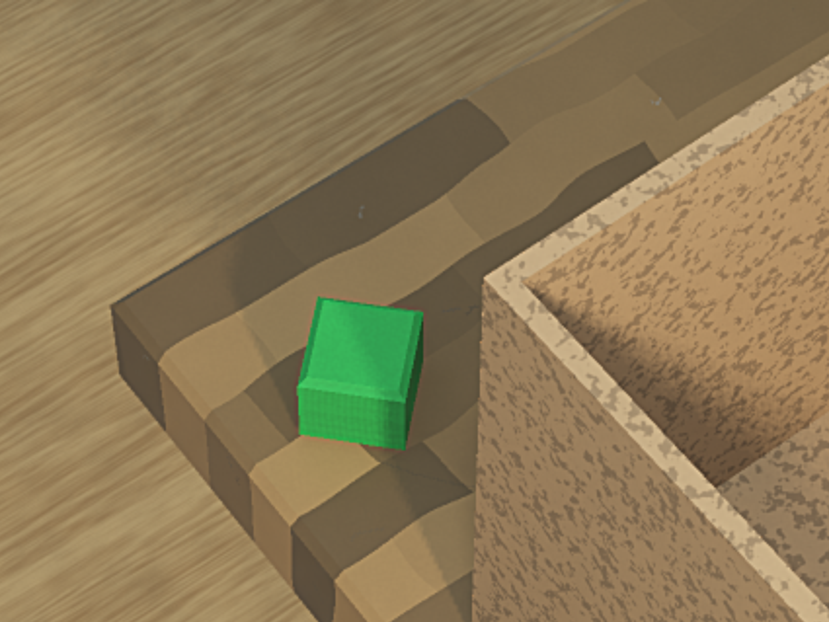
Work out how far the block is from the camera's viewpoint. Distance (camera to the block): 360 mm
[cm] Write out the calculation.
Distance ≈ 36.0 cm (from the question)
No estimate is needed, so the answer is 36.0 cm.
